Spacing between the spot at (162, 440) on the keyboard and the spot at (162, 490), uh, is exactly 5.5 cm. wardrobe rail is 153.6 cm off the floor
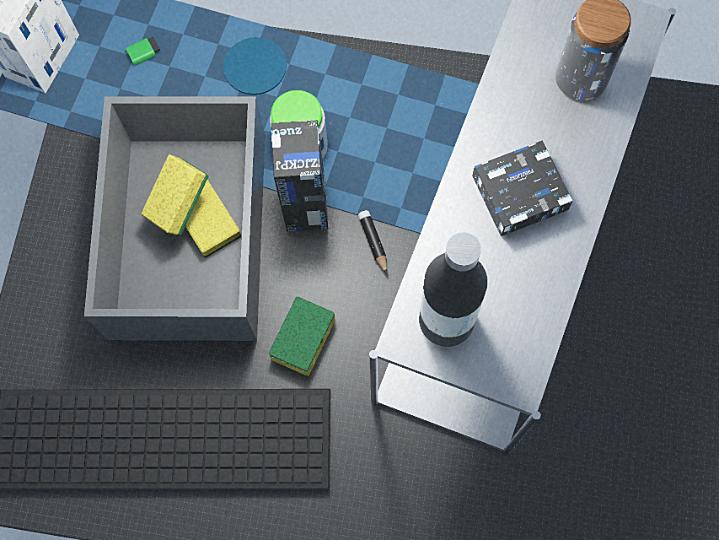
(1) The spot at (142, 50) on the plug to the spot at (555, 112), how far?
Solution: Around 55.5 cm.
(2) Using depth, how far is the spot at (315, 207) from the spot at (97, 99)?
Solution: Around 33.6 cm.
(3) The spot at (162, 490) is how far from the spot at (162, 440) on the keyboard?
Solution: 5.5 cm.
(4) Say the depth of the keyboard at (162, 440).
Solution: Around 115.1 cm.
